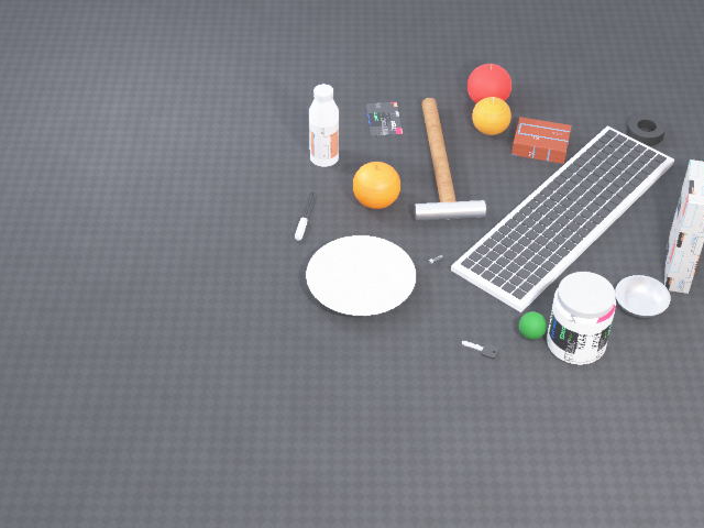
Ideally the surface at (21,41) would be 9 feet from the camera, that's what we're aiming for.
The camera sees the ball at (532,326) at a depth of 6 feet.
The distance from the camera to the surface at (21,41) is 8 feet.
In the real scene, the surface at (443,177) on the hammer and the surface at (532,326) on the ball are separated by 1 foot, point to point.
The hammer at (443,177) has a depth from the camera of 7 feet.
